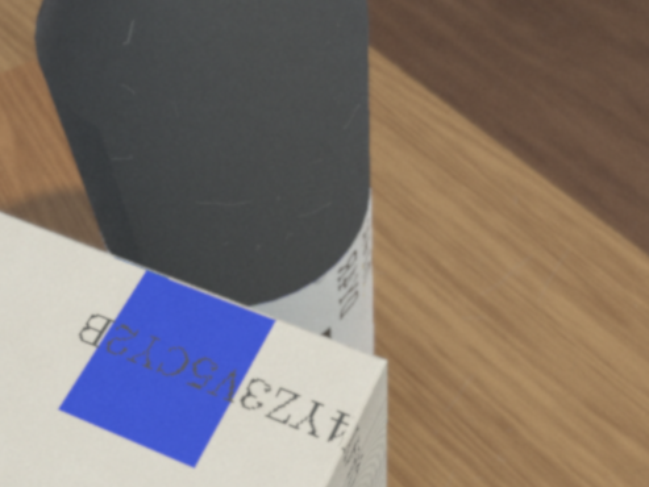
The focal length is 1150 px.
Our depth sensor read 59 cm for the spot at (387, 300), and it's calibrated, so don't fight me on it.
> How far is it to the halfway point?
It works out to 29.5 cm.
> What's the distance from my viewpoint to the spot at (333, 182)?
The camera is 35.6 cm from the spot at (333, 182).
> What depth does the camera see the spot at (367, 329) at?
The camera is 46.9 cm from the spot at (367, 329).
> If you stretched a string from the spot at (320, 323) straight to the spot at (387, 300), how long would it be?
Straight line: 18 cm.
